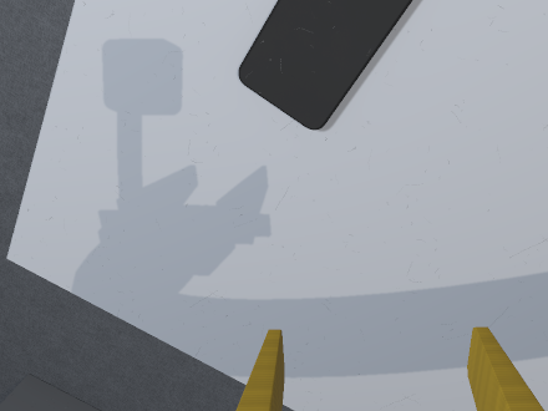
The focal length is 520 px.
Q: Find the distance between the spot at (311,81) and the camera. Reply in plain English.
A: The spot at (311,81) sits 350 millimeters from the camera.
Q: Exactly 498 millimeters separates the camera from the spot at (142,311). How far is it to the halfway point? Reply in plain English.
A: That comes to 249 millimeters.
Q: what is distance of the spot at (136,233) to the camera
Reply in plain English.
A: The depth of the spot at (136,233) is 457 millimeters.
